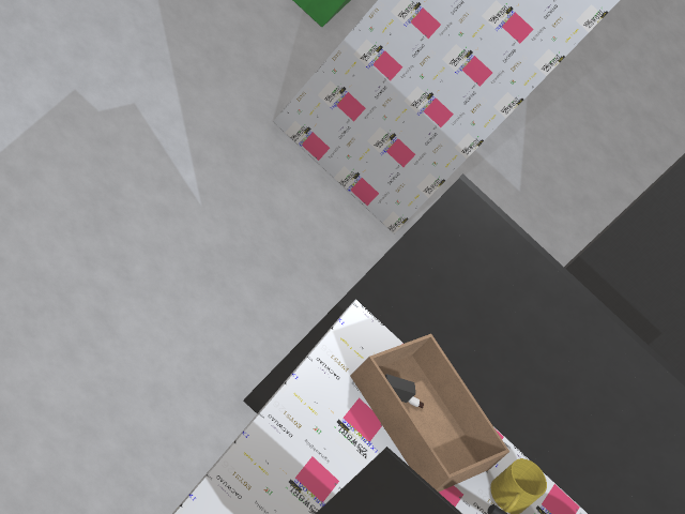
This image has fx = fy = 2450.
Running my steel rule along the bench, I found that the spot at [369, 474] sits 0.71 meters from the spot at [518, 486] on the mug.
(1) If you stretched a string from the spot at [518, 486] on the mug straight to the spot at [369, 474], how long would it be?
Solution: 0.71 meters
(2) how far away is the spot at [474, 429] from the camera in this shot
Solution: 5.14 meters
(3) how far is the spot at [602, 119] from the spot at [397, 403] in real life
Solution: 2.61 meters
